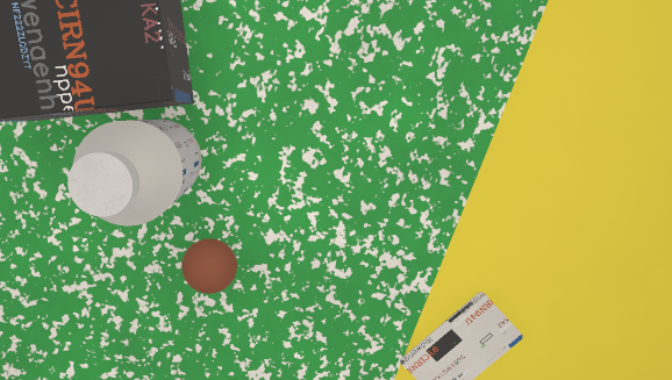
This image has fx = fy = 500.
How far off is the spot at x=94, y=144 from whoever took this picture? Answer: I'd estimate 24.3 cm.
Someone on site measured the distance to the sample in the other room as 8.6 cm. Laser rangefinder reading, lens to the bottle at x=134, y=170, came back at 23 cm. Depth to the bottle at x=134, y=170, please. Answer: 23 cm.
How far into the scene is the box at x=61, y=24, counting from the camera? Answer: The depth is 25.7 cm.
